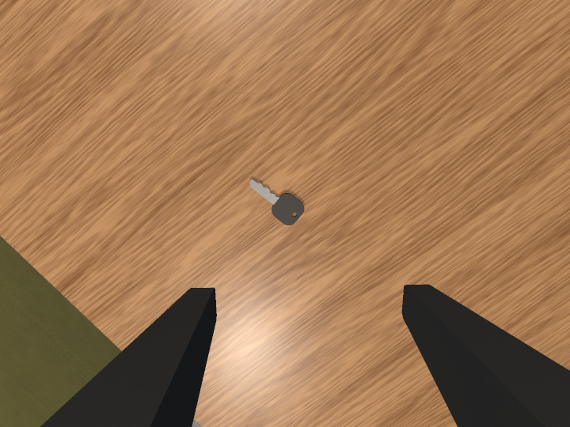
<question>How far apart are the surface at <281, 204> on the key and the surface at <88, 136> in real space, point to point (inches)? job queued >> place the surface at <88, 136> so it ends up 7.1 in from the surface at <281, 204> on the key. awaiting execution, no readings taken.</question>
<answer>about 6.3 in</answer>
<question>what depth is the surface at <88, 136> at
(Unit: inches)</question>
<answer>about 11.8 in</answer>
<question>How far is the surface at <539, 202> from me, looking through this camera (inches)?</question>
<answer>about 12.9 in</answer>
